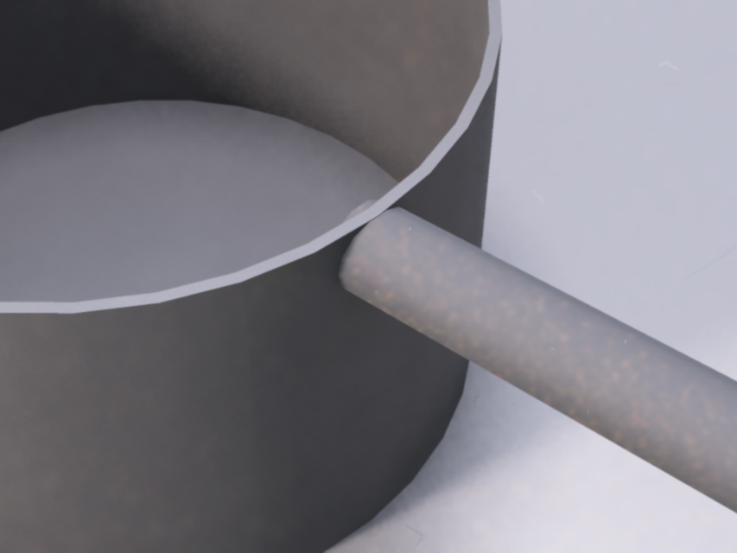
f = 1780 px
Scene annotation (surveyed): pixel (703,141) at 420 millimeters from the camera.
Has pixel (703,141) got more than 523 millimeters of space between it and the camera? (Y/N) N
